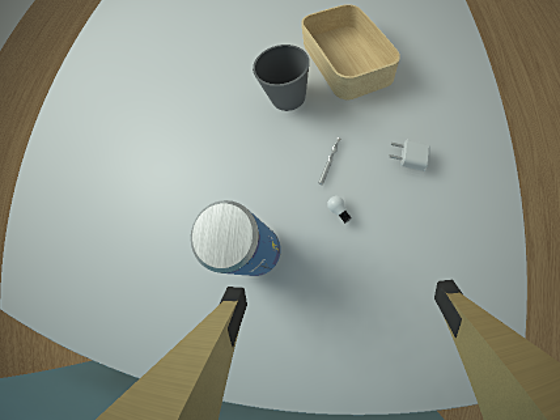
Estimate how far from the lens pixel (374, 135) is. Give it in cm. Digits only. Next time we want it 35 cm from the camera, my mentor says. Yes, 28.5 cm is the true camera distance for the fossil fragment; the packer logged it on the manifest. 38.3
